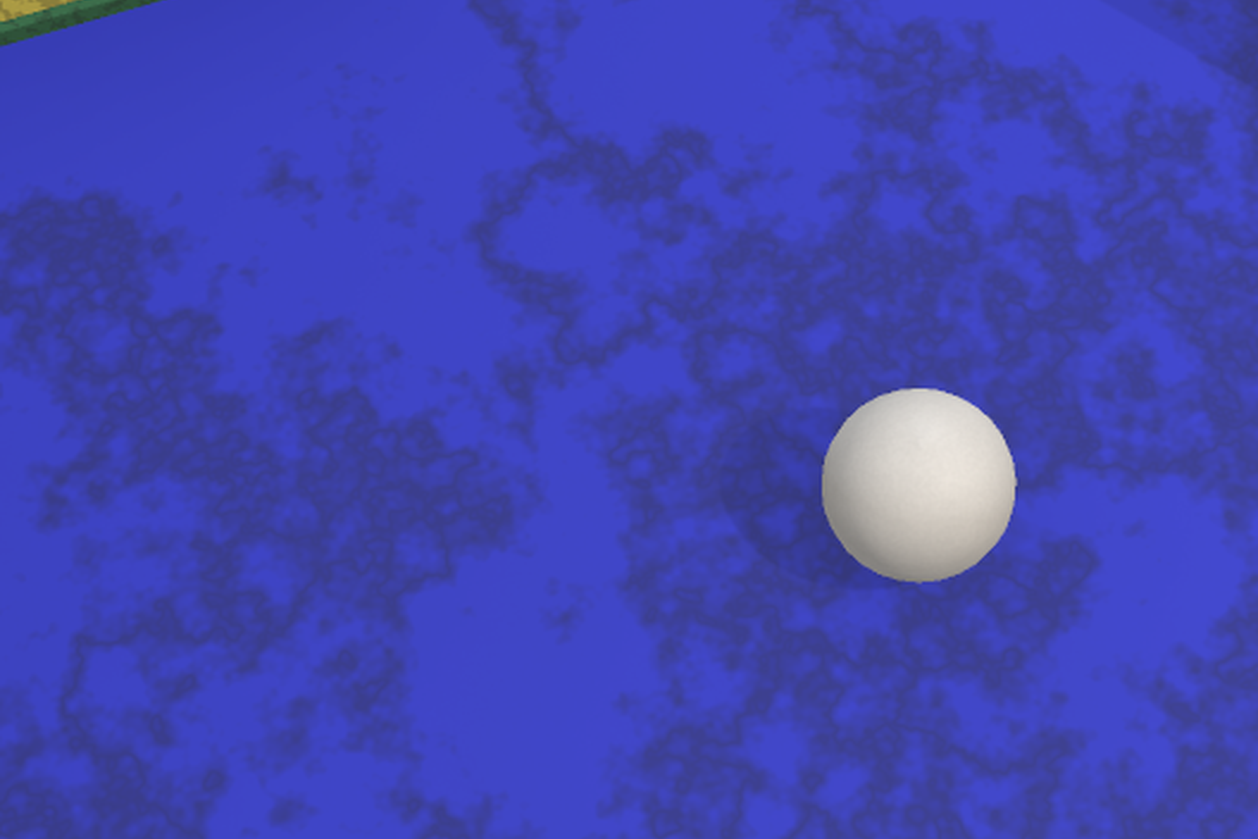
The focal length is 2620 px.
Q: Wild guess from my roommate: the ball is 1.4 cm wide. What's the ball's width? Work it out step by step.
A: Depth ≈ 42.3 cm
Edges: (823, 485), (1013, 485)
Size in the image = 1013 - 823 = 190 px
Actual size = depth · size in the image / focal length = 42.3 · 190 / 2620 = 3.1 cm
